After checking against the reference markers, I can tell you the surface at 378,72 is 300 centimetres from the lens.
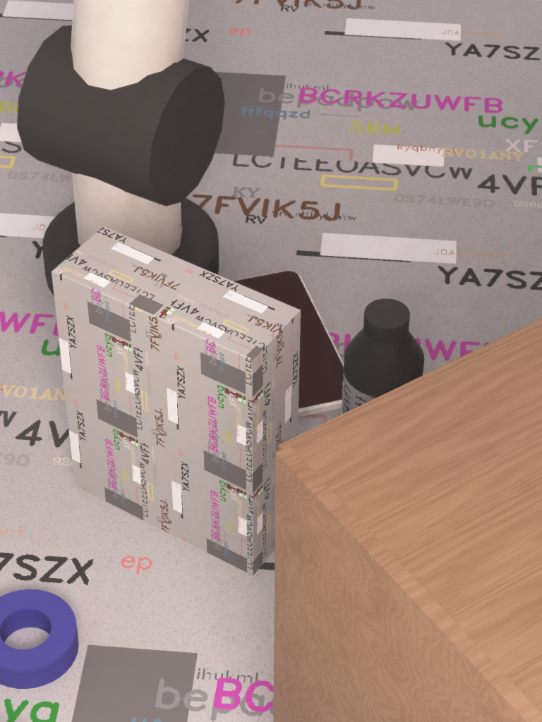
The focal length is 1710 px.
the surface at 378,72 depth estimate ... 300 centimetres
